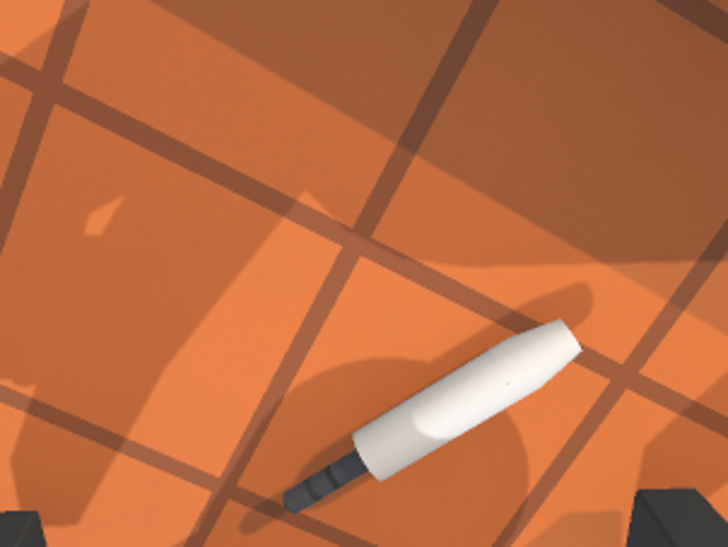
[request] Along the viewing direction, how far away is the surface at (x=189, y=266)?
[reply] Approximately 3.4 in.
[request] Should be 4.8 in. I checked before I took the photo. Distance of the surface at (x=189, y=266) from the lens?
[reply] 4.8 in.
